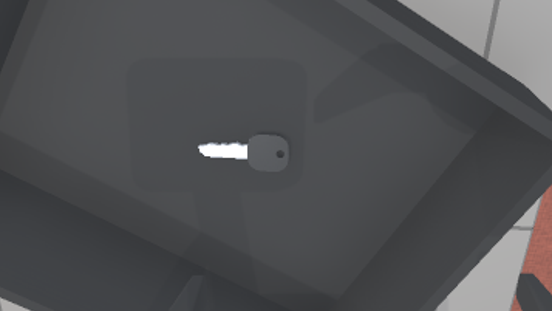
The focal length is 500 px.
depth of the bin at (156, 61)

222 mm

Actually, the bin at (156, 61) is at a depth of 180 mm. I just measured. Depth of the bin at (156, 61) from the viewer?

180 mm

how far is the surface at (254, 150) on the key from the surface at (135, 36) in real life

58 mm

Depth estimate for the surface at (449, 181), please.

181 mm

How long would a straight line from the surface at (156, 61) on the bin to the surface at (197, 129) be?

29 mm

